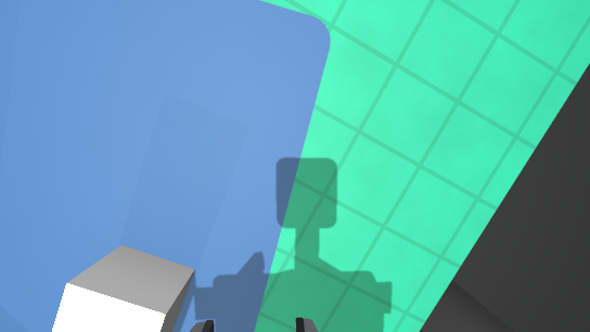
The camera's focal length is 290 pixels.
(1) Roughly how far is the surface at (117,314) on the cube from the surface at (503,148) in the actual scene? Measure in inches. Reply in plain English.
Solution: Between the surface at (117,314) on the cube and the surface at (503,148), the distance is 11.3 inches.
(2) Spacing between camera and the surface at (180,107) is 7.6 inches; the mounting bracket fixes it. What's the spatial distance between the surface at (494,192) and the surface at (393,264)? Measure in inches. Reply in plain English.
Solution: The 3D distance between the surface at (494,192) and the surface at (393,264) comes to 3.5 inches.
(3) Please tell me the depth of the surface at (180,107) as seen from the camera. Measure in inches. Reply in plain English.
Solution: Measured from the camera, the surface at (180,107) is 7.6 inches away.
